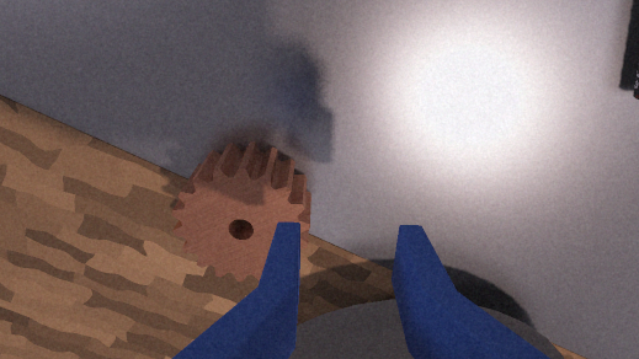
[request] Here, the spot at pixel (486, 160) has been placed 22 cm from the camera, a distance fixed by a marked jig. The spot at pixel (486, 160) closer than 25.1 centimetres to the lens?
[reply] Yes.
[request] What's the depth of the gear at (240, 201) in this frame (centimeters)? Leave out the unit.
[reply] 19.3
